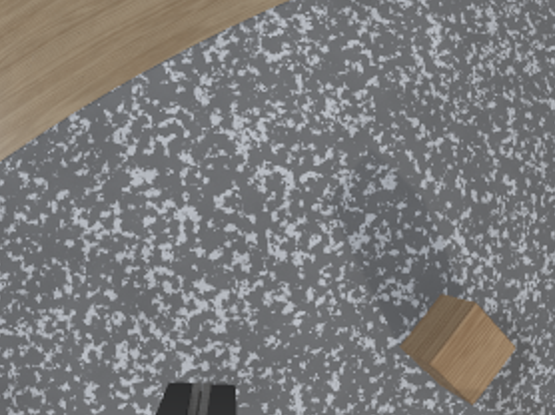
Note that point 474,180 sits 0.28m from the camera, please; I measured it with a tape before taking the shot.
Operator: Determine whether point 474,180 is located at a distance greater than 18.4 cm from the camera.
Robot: Yes
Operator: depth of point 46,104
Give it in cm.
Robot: About 81.1 cm
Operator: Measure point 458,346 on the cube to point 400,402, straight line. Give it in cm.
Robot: About 6.1 cm
